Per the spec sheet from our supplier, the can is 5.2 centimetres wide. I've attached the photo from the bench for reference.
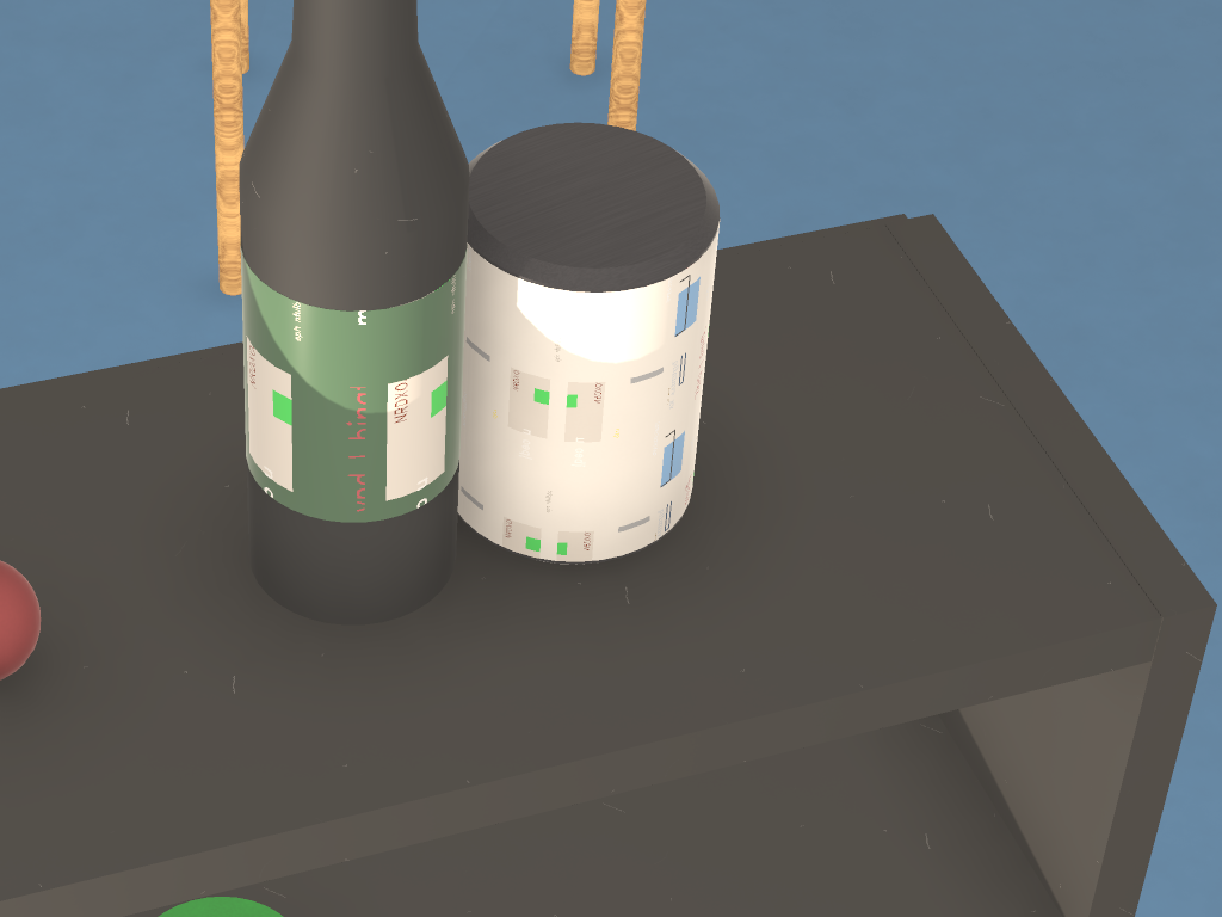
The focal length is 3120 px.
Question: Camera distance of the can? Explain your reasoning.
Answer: True size ~ 5.2 cm, as given
Edge pixels: (464, 339), (705, 347)
Size in pixels = sqrt((705 - 464)**2 + (347 - 339)**2) = 241 px
Depth = focal length * true size / size in pixels = 3120 * 5.2 / 241 = 67.3 cm
